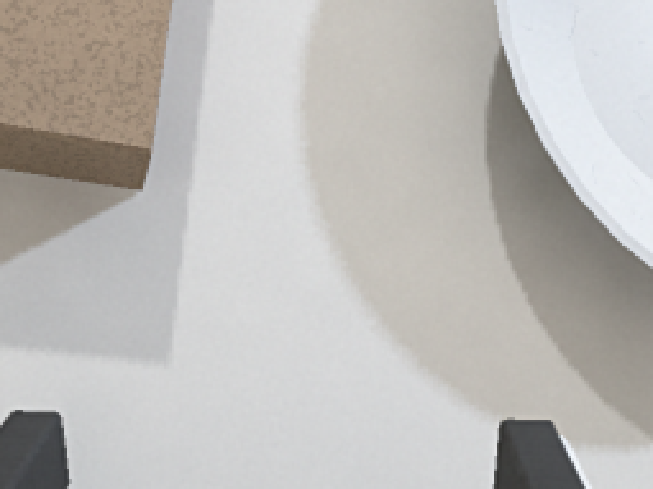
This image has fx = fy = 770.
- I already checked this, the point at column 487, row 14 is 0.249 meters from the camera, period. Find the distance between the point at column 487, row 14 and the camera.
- 0.249 meters
